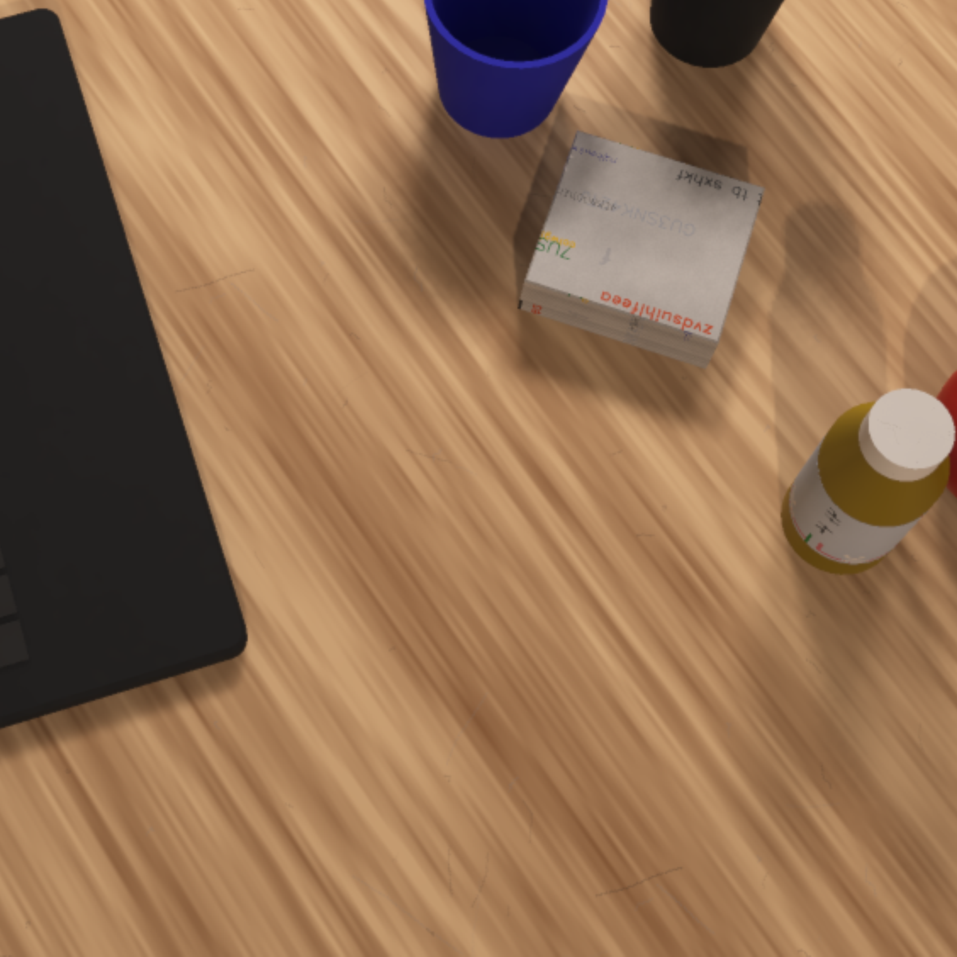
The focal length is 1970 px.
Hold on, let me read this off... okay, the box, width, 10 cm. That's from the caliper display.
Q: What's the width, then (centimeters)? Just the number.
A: 10
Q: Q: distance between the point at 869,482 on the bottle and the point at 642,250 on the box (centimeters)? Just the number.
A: 18.3
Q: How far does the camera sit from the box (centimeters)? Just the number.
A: 100.2
